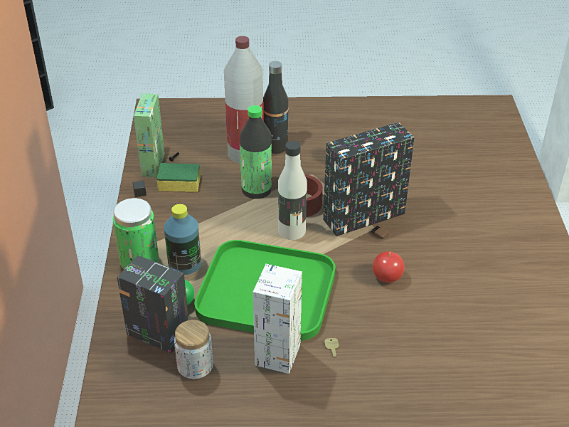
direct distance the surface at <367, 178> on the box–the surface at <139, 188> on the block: 1.7ft
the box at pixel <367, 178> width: 0.6ft
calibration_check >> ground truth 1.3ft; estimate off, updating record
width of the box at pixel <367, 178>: 1.3ft
